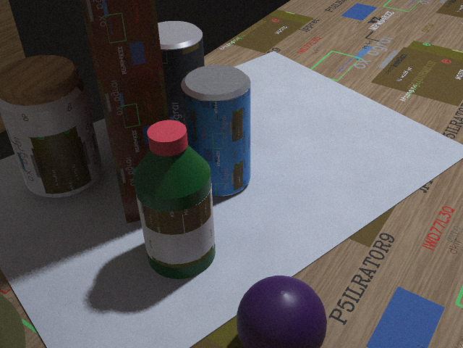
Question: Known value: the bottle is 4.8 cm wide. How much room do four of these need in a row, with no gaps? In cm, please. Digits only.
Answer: 19.2

